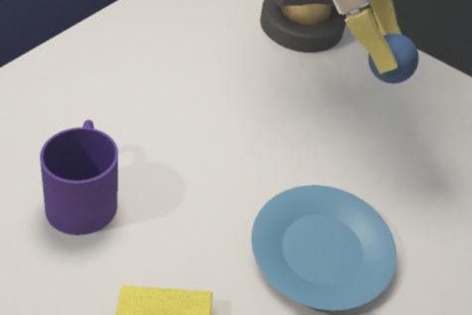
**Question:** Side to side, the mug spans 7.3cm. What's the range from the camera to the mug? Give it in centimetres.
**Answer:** The camera is 78.7cm from the mug.

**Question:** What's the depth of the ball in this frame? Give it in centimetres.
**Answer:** 76.9cm.

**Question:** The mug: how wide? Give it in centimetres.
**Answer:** 7.3cm

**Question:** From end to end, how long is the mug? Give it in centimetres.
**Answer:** It's 11.3cm long.

